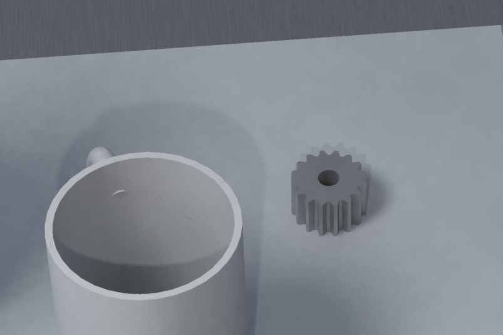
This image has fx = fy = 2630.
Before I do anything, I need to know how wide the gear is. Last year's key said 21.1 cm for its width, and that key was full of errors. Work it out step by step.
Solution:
Depth ≈ 116.4 cm
Endpoints: (291, 193), (366, 193)
Size in the image = 366 - 291 = 75 px
Real size = depth · size in the image / focal length = 116.4 · 75 / 2630 = 3.3 cm
